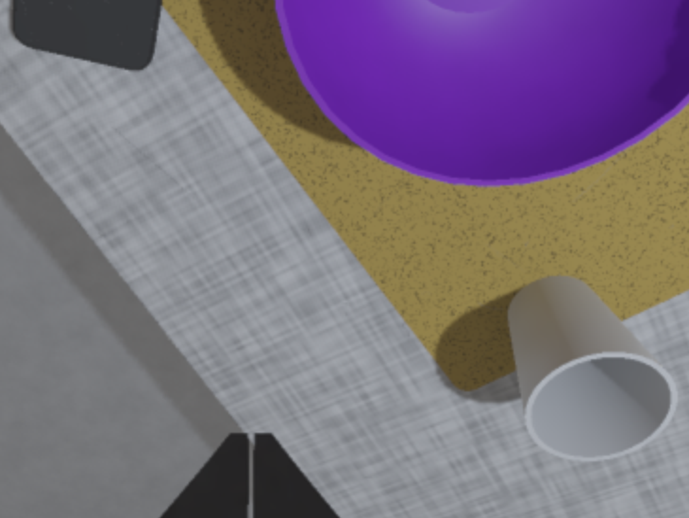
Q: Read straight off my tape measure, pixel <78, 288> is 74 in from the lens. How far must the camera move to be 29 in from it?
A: Going by the figure you gave, it's 45 in.
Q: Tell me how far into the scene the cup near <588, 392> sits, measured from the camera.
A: 25.1 in from the camera.
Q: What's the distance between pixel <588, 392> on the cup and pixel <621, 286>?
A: 3.6 in
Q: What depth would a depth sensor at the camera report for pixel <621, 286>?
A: The depth is 25.9 in.
